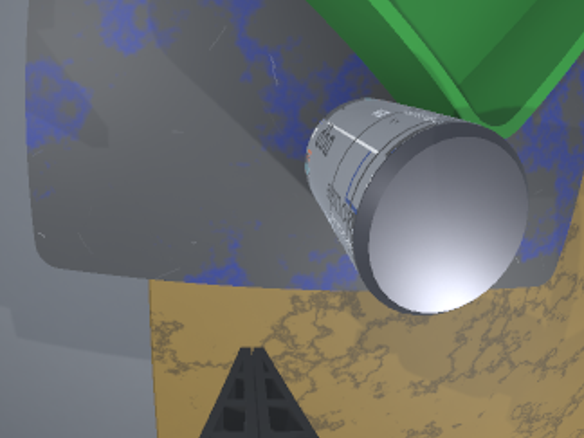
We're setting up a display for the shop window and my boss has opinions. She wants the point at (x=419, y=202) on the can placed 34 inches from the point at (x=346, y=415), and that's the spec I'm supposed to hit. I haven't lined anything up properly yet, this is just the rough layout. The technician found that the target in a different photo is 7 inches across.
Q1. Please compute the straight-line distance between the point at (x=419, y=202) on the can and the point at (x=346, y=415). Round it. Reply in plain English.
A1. The point at (x=419, y=202) on the can and the point at (x=346, y=415) are 10 inches apart.

